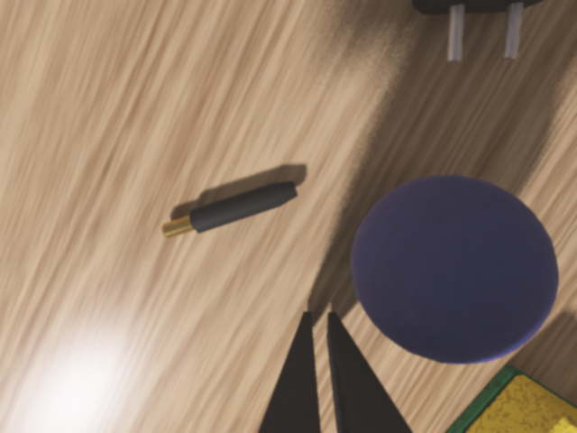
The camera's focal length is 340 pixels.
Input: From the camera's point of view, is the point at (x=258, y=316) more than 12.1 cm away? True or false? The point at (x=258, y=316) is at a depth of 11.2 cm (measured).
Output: false
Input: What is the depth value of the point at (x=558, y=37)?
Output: That's 10.1 cm.
